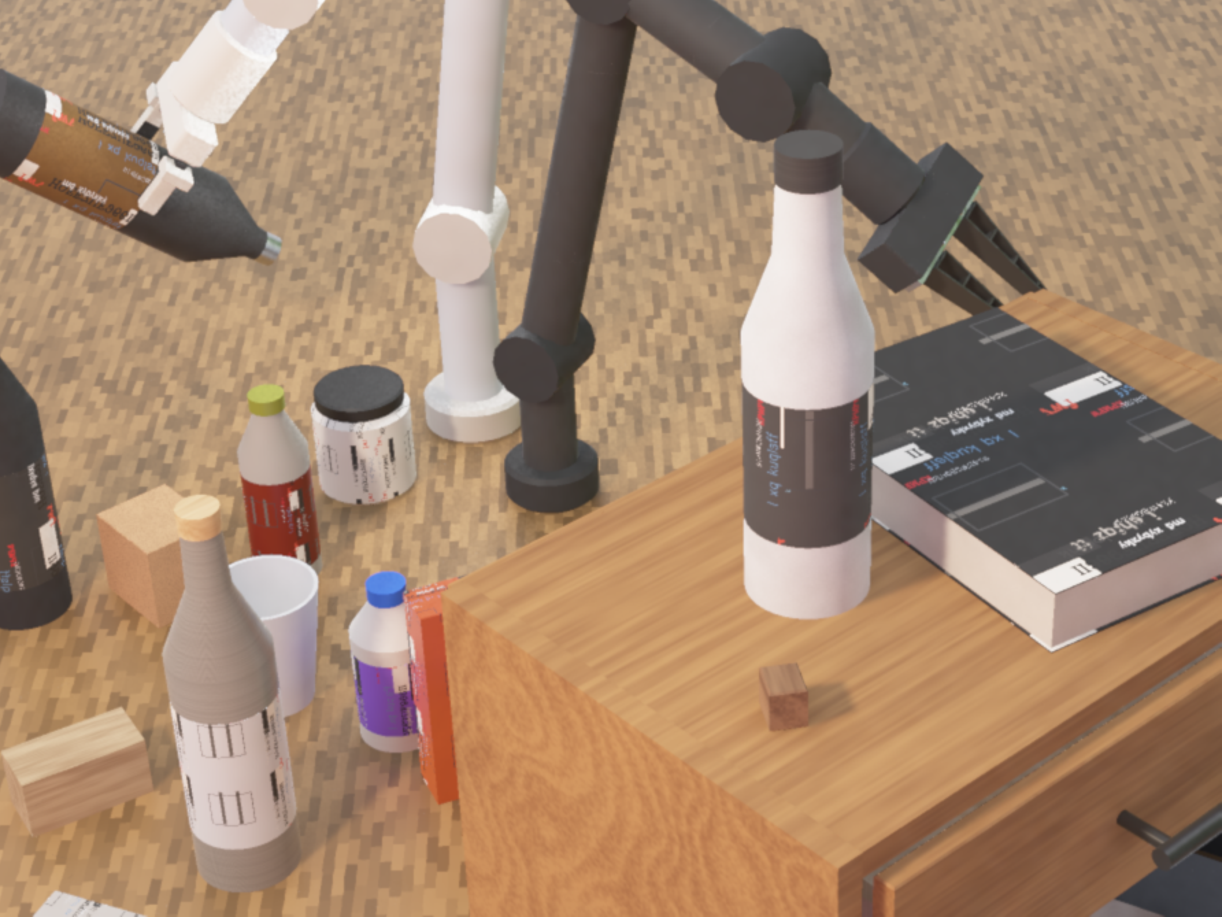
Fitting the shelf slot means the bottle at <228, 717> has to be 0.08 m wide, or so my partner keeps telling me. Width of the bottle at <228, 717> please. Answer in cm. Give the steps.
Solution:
Distance from the camera ~ 162.6 cm
Edge pixels: (170, 700), (278, 685)
Apparent size = sqrt((278 - 170)**2 + (700 - 685)**2) = 109 px
Focal length ~ 2390 px
Real size = distance from the camera * apparent size / focal length = 162.6 * 109 / 2390 = 7.4 cm
